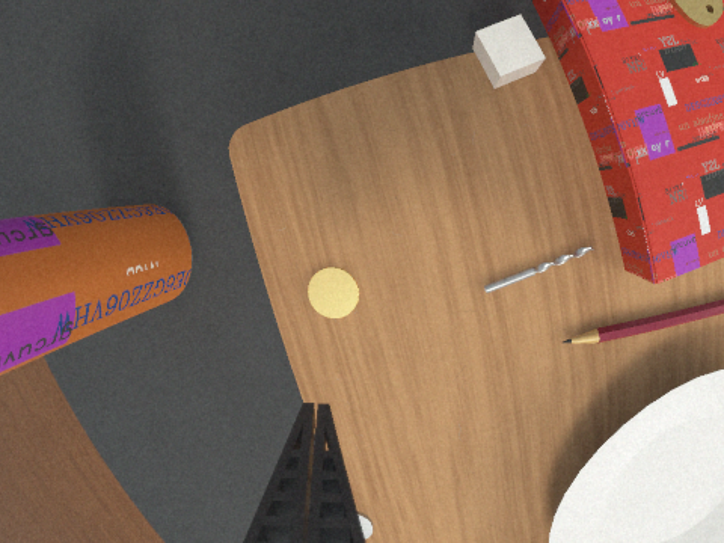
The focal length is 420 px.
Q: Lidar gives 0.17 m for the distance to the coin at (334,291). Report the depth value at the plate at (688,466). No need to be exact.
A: 0.15 m from the camera.
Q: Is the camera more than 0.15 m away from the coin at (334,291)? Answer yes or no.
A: Yes.
